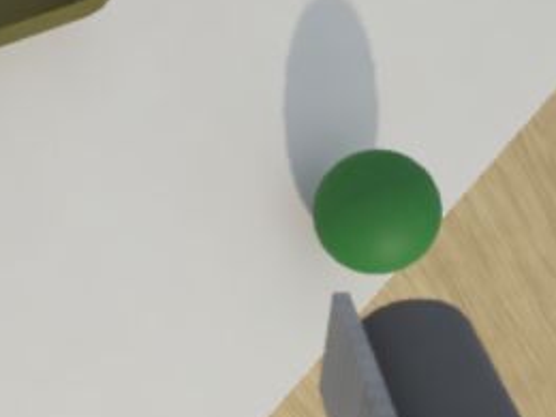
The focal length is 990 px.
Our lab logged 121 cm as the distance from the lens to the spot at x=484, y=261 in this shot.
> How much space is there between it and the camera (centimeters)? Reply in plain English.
121 centimetres from the camera.
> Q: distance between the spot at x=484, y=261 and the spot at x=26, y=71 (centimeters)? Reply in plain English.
It comes to 98.4 centimetres.
